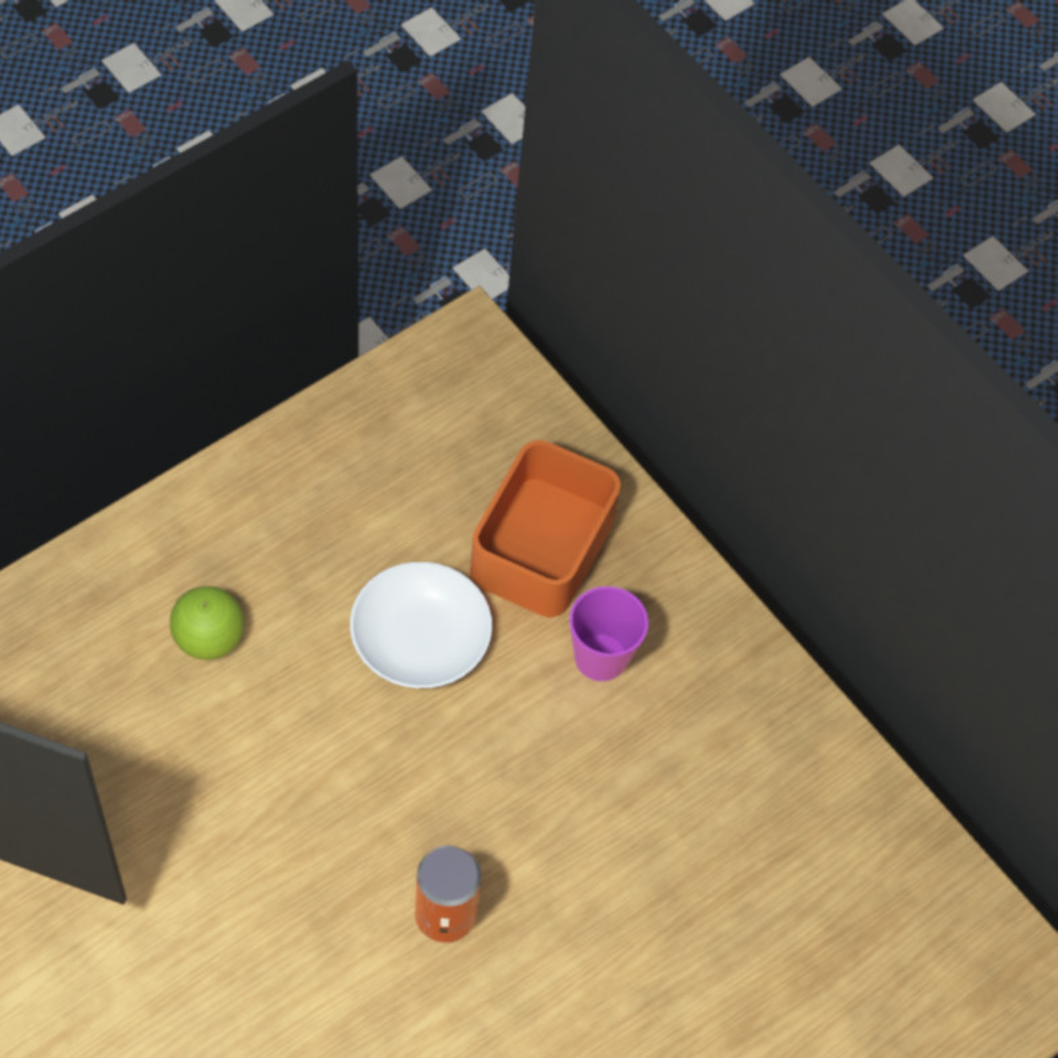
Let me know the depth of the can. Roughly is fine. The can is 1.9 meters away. 1.9 meters
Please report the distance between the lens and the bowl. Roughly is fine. 2.1 meters
